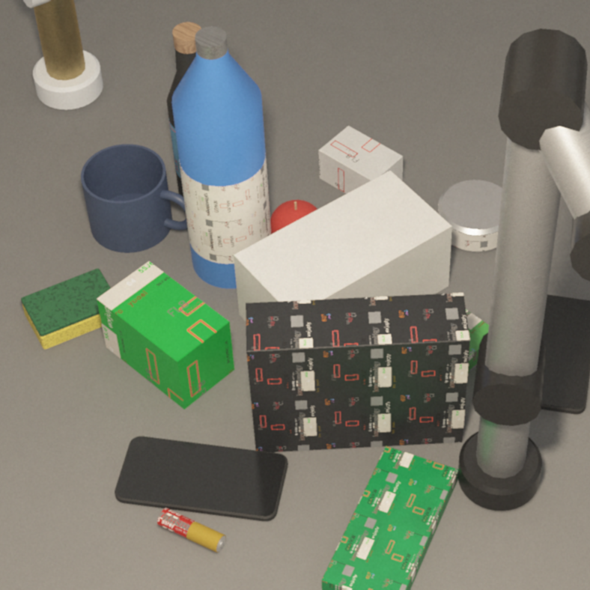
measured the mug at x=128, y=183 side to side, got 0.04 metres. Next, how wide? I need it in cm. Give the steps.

Actual size = 4.0 cm, as given
So the width is 4.0 cm.
